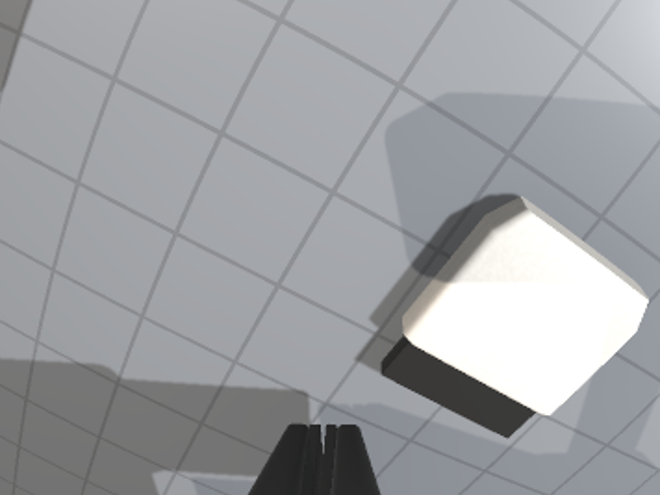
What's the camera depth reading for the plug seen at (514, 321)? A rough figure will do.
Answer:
9 centimeters
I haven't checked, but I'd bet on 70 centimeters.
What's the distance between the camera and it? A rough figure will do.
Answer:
9 centimeters
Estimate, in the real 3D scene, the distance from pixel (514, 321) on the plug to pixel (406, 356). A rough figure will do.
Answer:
2 centimeters
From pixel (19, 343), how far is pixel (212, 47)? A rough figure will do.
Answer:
8 centimeters
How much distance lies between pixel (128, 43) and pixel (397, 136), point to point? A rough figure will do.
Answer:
5 centimeters
